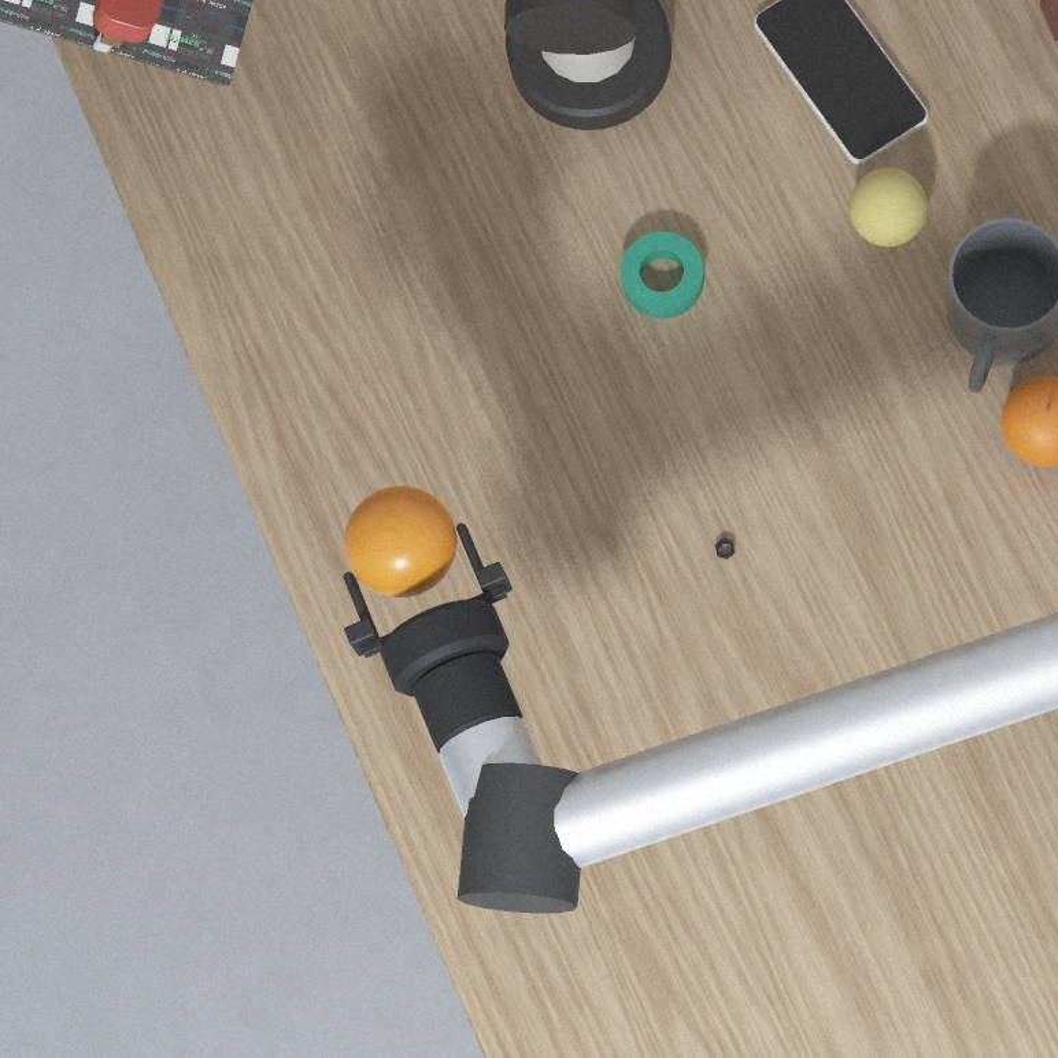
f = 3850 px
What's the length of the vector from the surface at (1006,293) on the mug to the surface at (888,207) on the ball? 0.11 m
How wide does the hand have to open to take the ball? 0.05 m
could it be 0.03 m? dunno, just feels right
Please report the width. 0.05 m
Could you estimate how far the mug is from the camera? 2.78 m
